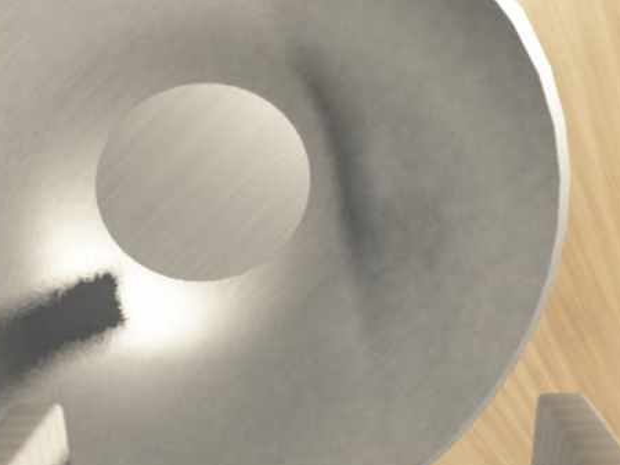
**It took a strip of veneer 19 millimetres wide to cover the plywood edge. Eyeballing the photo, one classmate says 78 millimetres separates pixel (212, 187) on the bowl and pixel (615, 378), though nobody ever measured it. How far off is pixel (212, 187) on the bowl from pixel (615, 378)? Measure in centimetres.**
24.7

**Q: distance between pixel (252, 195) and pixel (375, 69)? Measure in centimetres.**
6

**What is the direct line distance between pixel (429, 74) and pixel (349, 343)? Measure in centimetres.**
9.6

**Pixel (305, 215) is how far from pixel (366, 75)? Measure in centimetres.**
5.6

